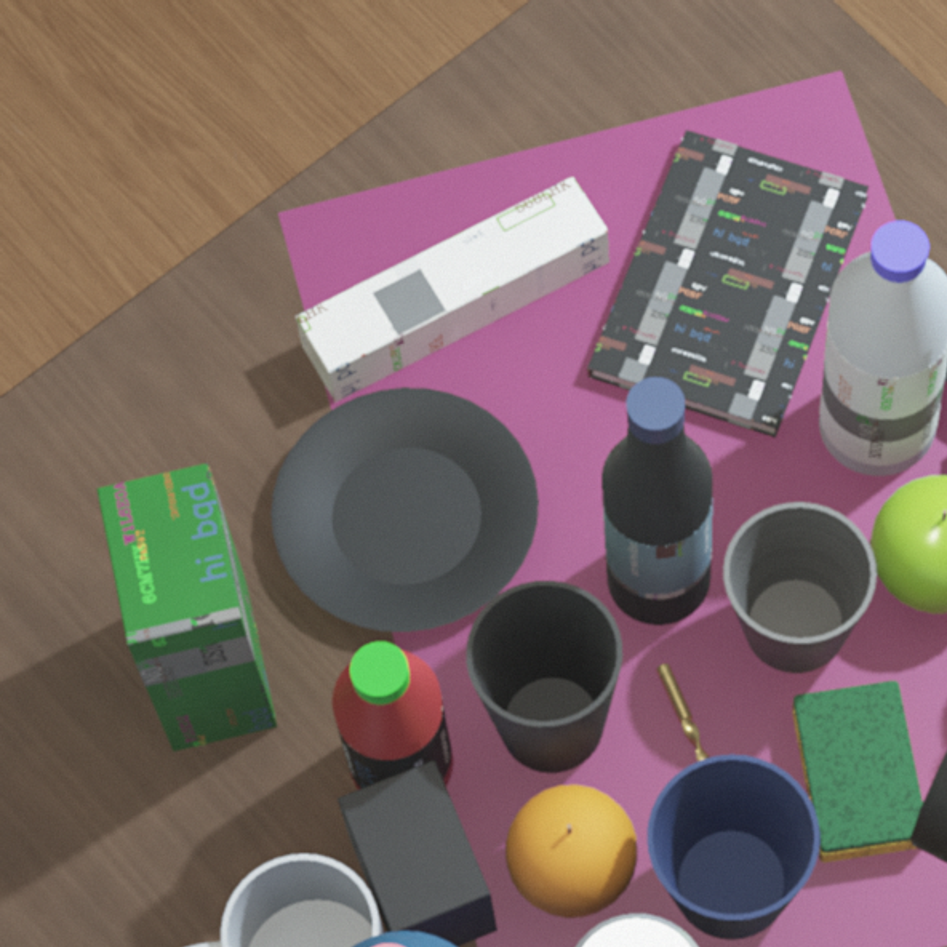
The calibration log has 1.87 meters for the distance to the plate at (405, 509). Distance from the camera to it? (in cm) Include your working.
Depth ~ 187.0 cm (given)
There's nothing to calculate: the depth is 187.0 cm.
